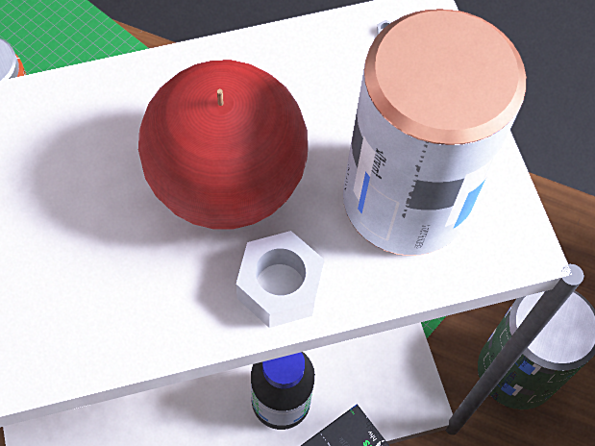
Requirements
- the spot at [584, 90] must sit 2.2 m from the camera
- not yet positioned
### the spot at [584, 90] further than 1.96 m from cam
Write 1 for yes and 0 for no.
0

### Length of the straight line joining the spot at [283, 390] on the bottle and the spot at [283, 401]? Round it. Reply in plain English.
Looks like 0.01 m.

